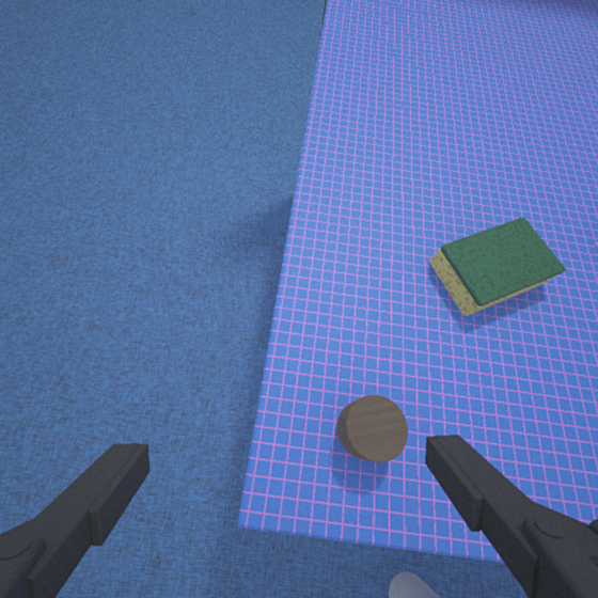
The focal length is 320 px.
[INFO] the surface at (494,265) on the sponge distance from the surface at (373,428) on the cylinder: 7.1 inches.
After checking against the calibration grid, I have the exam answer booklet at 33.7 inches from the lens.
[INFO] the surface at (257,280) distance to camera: 40.2 inches.
